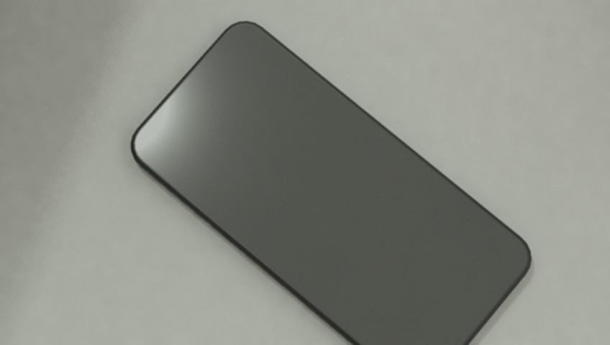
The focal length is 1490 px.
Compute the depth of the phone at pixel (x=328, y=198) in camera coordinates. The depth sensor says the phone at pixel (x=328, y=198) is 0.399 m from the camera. 0.399 m
